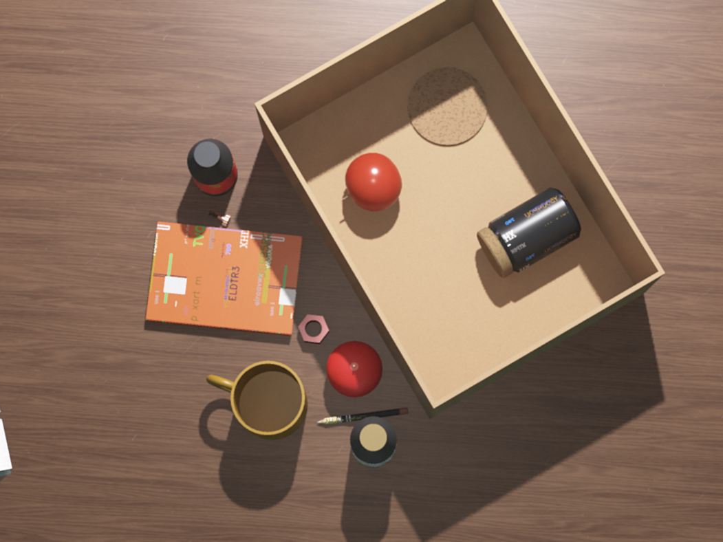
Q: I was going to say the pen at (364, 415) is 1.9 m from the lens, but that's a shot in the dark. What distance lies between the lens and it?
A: approximately 2.23 m
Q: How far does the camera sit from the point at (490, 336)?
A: approximately 2.25 m
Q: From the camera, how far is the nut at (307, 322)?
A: approximately 2.24 m
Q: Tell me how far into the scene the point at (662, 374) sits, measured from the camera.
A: approximately 2.25 m
